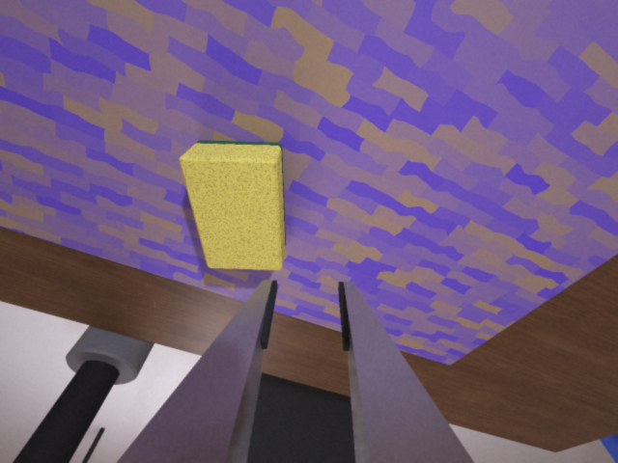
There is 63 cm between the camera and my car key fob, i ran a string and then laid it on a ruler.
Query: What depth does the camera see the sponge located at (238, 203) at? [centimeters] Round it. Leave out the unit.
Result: 19
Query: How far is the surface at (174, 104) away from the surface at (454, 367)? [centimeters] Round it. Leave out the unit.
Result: 45
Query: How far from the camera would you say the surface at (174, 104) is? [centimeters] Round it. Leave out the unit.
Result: 19
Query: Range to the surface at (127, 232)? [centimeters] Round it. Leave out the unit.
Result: 26
